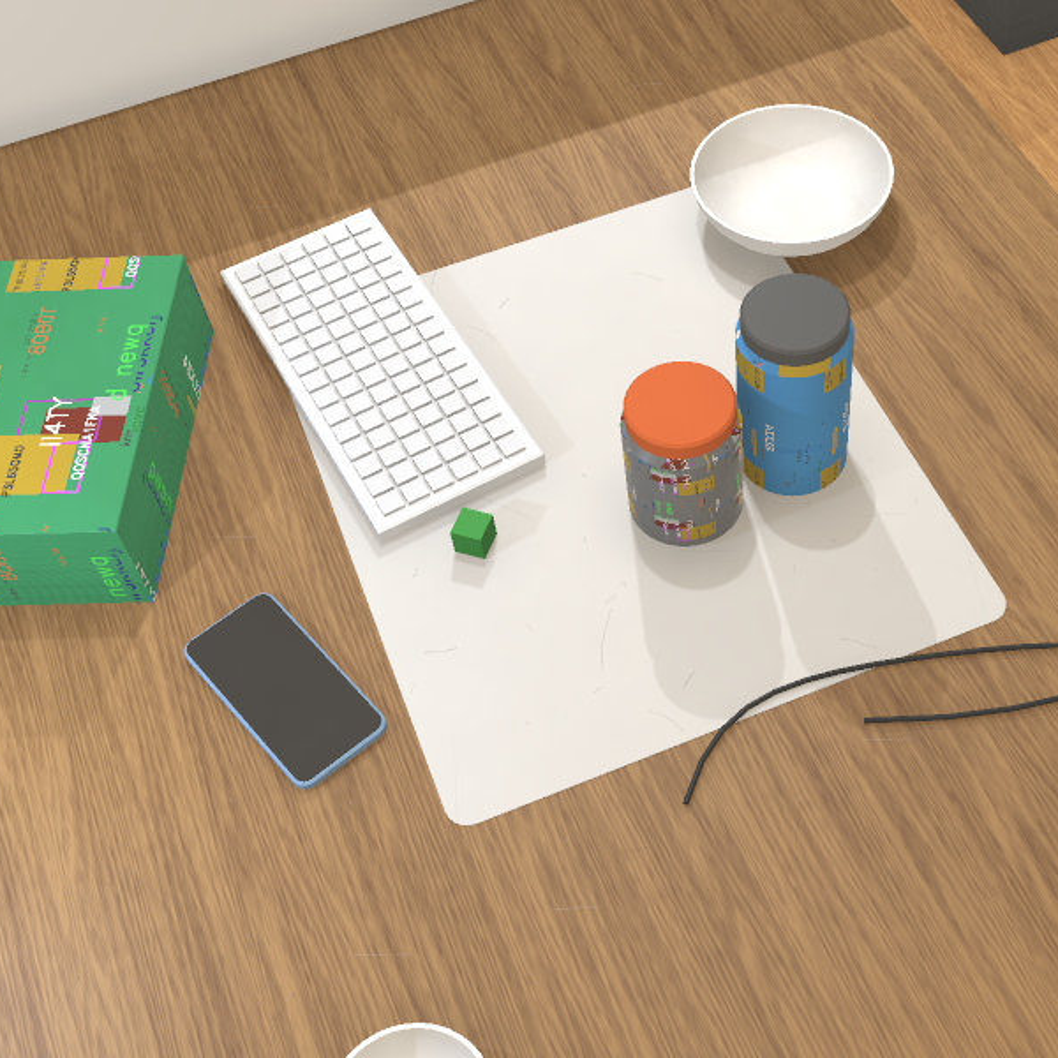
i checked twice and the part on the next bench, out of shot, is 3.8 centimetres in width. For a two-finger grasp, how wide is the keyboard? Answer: 13 centimetres
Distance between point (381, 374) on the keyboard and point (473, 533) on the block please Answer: 17.1 centimetres
